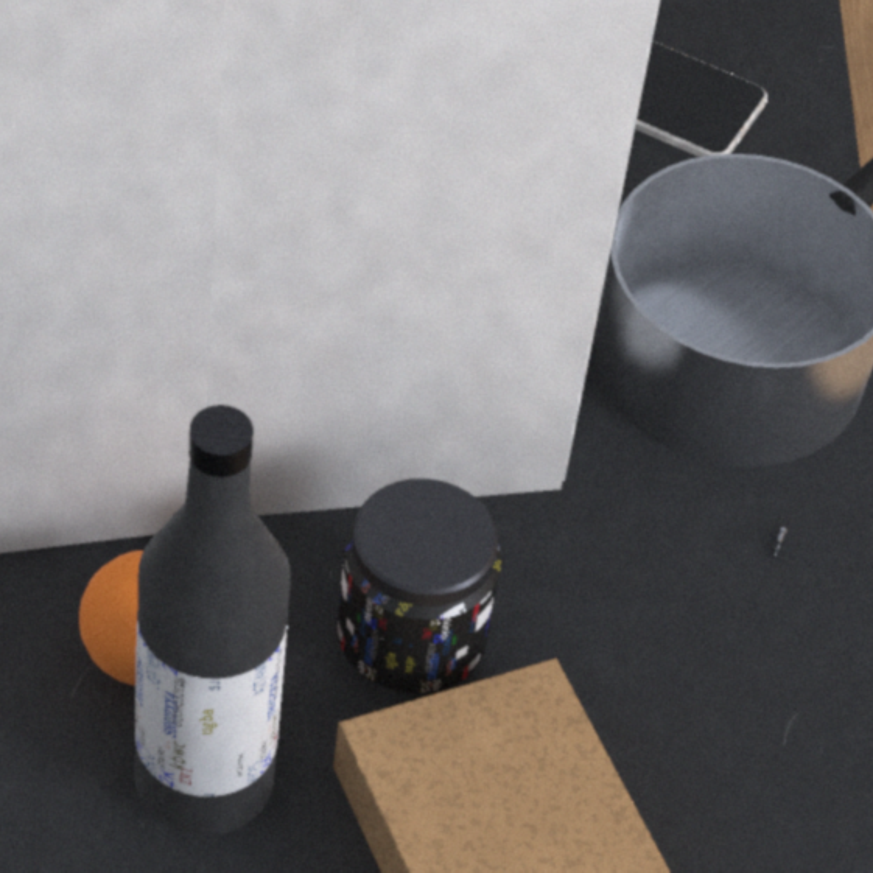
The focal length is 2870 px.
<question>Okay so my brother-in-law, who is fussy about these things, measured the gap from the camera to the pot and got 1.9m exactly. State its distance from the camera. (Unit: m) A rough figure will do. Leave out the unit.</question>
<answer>1.9</answer>
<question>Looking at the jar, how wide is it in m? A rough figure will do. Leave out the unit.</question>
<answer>0.1</answer>
